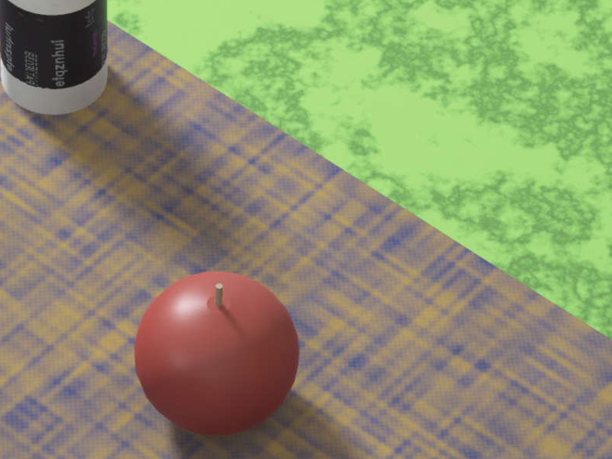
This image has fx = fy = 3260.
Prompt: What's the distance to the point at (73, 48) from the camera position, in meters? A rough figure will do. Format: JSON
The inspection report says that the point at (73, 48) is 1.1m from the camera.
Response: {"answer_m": 1.1}

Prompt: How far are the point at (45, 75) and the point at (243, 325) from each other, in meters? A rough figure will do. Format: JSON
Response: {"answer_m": 0.15}

